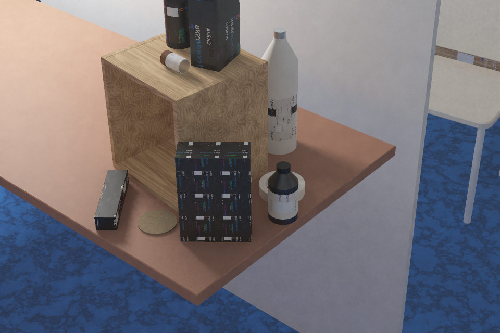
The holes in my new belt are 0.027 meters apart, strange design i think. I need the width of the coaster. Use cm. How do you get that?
Depth ~ 191.3 cm
Edges: (137, 222), (176, 222)
Size in pixels = 176 - 137 = 39 px
Focal length ~ 880 px
True size = depth * size in pixels / focal length = 191.3 * 39 / 880 = 8.5 cm
